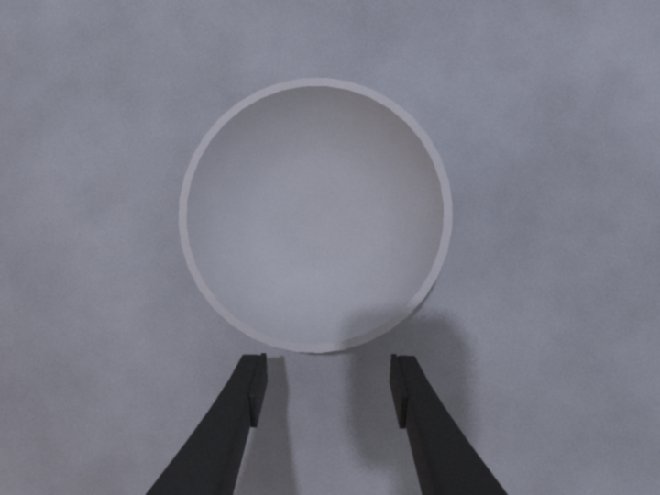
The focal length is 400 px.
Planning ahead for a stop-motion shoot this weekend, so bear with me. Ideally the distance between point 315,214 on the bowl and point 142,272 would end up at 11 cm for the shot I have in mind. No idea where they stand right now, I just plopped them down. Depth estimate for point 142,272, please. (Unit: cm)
17.6

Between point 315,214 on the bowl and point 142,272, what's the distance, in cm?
8.2

